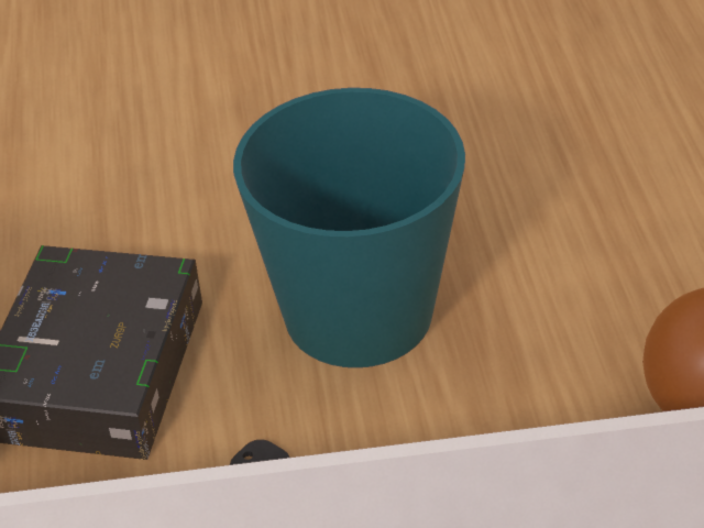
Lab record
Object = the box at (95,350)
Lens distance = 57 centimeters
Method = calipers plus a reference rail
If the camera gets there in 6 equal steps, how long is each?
9.5 centimeters
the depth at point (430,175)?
58.8 centimeters
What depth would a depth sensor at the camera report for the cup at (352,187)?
61.2 centimeters
